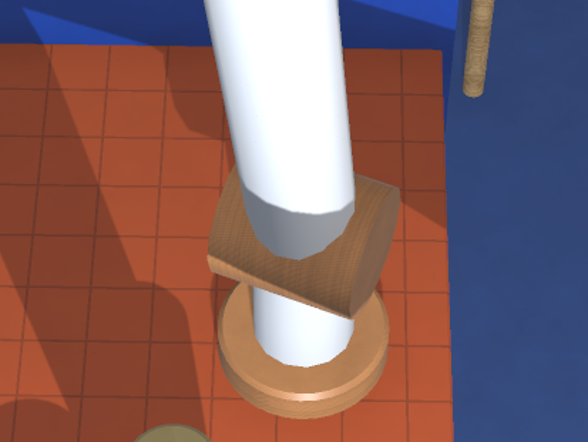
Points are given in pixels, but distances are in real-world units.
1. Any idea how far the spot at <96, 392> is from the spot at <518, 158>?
124 cm
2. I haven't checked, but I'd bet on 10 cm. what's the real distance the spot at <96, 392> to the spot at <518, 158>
About 124 cm, straight-line.
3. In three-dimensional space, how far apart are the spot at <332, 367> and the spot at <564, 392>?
About 101 cm, straight-line.
